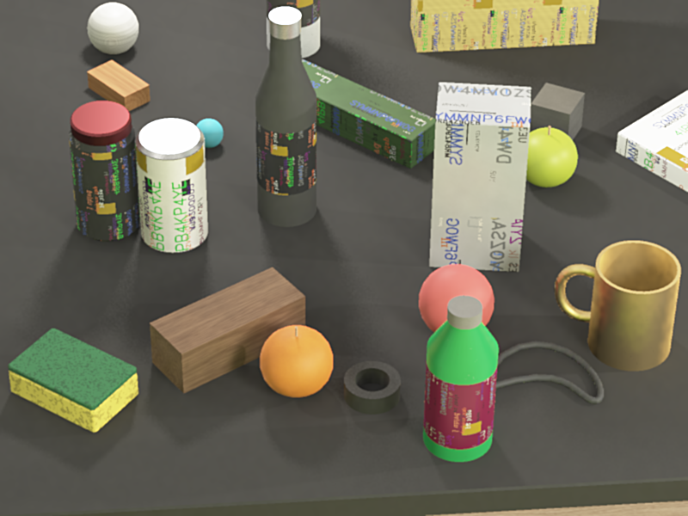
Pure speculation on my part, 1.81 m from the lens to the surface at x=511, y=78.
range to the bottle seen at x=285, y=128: 2.07 m
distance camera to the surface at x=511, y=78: 2.36 m
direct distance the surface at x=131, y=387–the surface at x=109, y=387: 0.03 m
